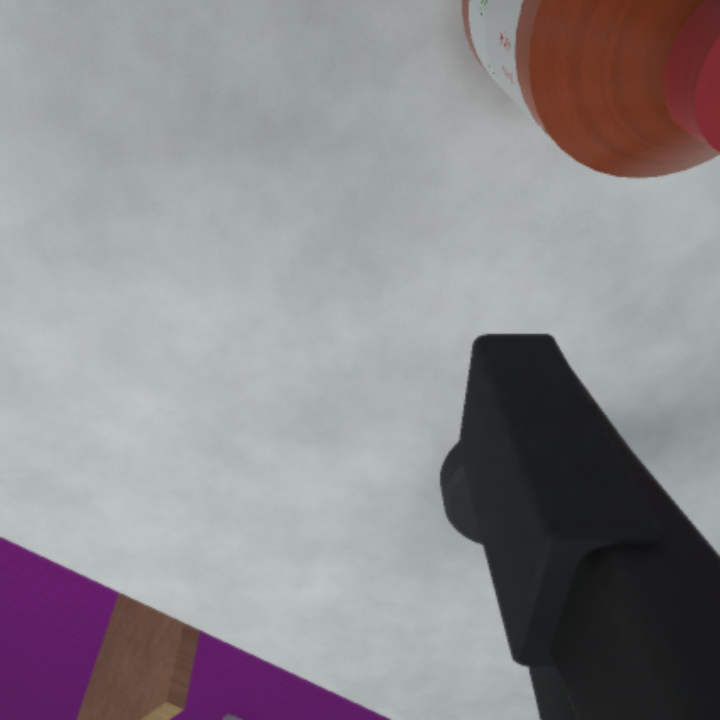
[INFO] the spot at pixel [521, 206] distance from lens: 27.1 cm
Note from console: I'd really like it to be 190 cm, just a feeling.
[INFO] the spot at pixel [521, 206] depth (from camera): 27.1 cm
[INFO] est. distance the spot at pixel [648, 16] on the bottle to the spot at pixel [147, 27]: 17.8 cm
